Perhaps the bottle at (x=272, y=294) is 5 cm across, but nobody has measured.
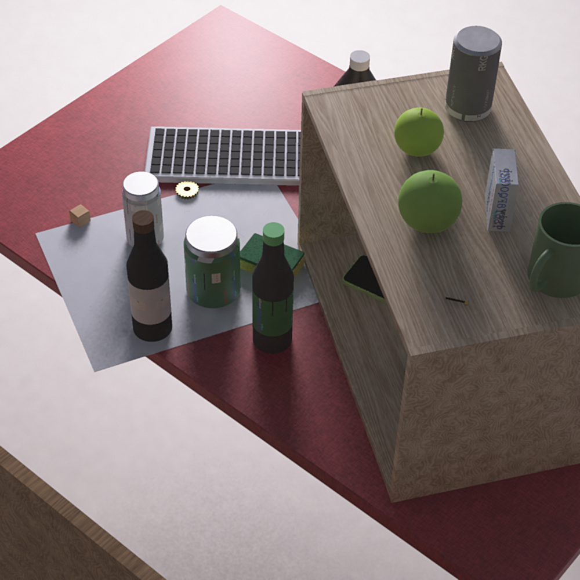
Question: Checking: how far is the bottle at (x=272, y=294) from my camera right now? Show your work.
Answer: True span ≈ 5.9 cm
Opposite edges: (252, 287), (293, 287)
Apparent span = 293 - 252 = 41 px
Focal length ≈ 1320 px
Depth = focal length * true span / apparent span = 1320 * 5.9 / 41 = 190.0 cm
